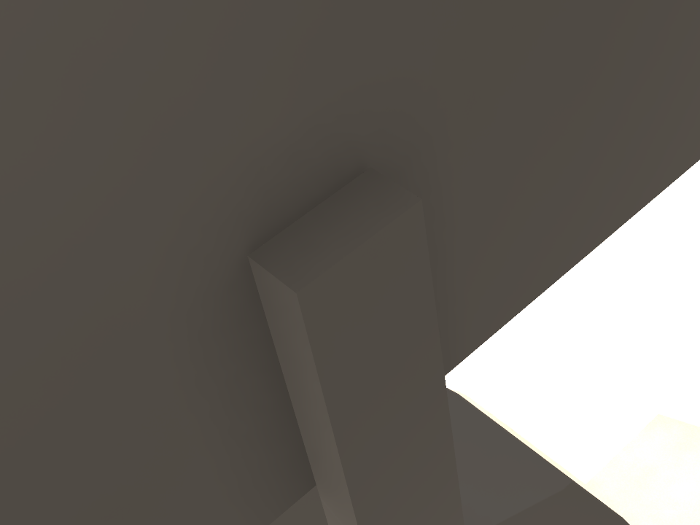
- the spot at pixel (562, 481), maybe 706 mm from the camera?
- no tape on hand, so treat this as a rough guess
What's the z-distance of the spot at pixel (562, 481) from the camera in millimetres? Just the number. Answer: 597
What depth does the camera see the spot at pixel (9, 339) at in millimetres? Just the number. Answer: 314
